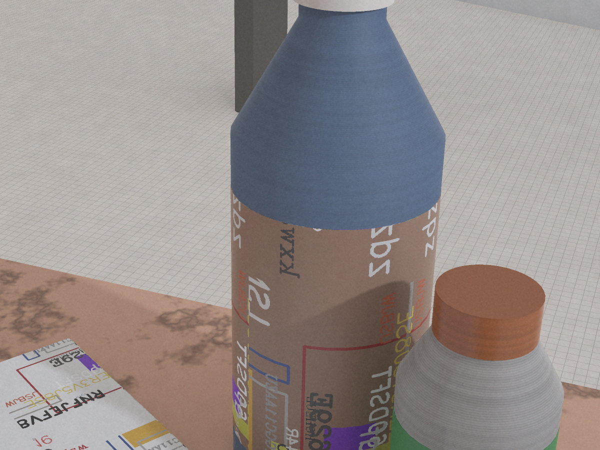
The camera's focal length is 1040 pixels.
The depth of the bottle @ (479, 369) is 278 millimeters.
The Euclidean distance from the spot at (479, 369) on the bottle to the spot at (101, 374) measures 166 millimeters.
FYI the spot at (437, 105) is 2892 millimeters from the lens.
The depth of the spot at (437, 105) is 2892 millimeters.
